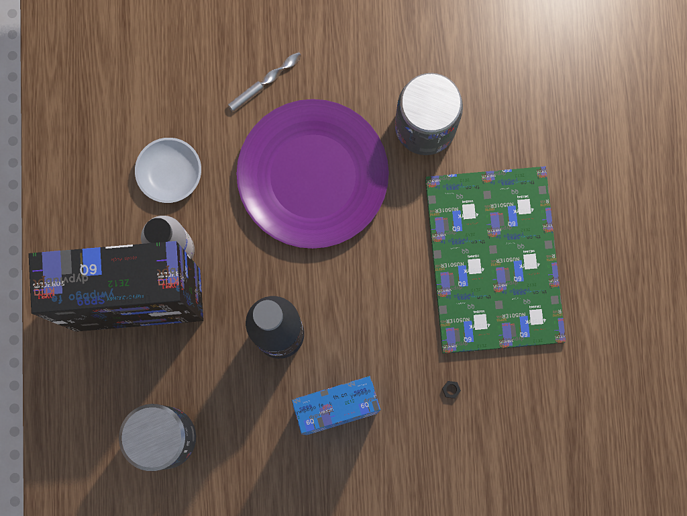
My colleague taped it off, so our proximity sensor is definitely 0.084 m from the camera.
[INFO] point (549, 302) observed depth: 1.5 m
